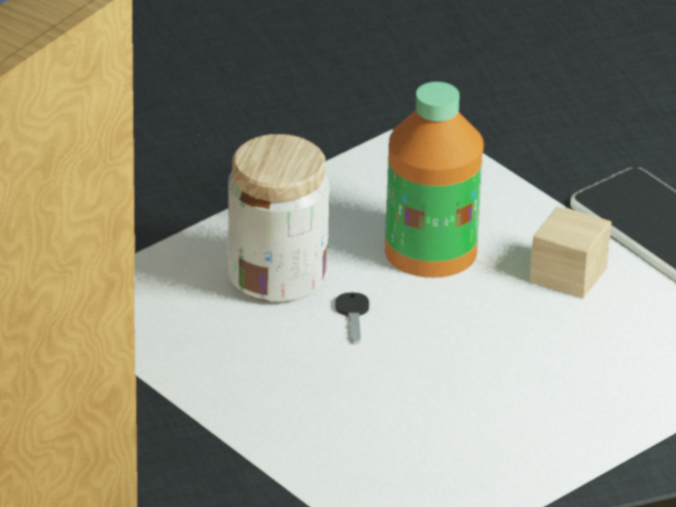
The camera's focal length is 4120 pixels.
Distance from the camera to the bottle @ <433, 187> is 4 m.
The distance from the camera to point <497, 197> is 4.2 m.
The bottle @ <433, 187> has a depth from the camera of 4 m.
